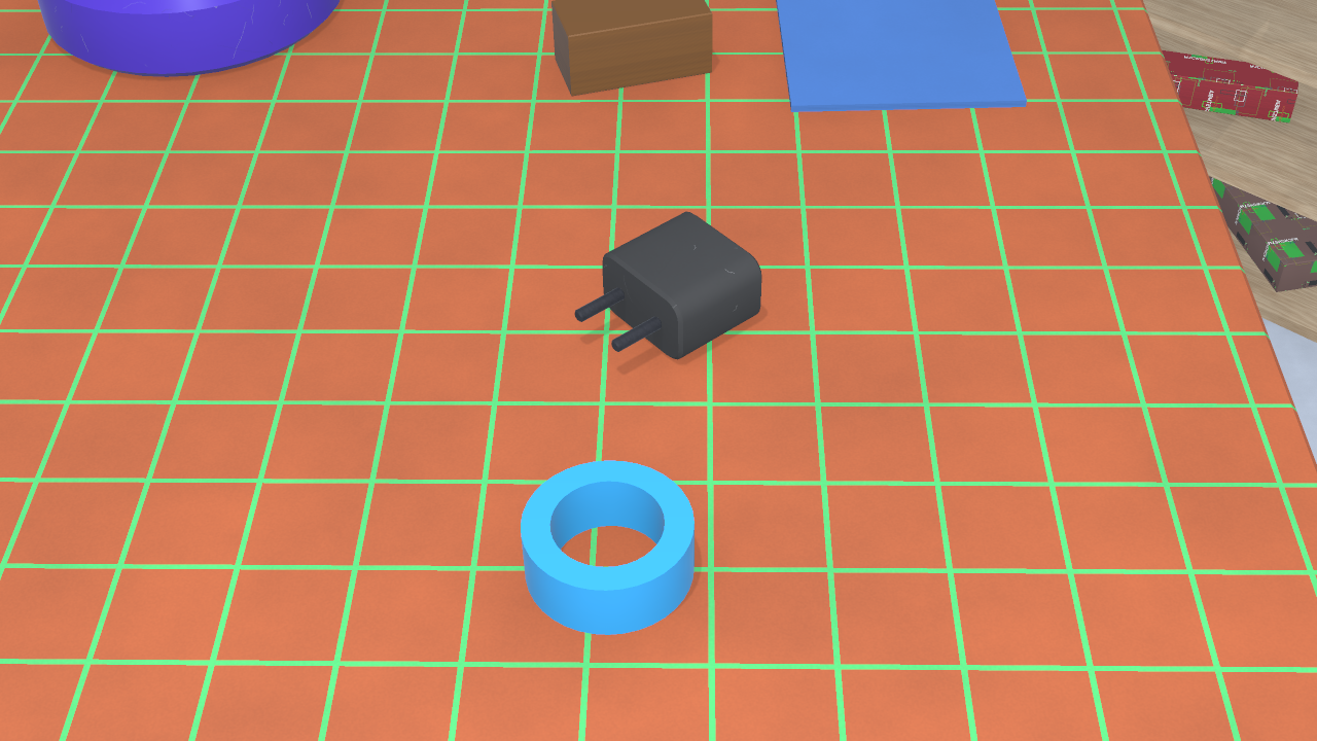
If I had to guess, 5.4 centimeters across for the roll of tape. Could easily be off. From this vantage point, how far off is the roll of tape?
45 centimeters
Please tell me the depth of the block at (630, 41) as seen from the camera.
64.8 centimeters
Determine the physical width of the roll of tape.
4.7 centimeters
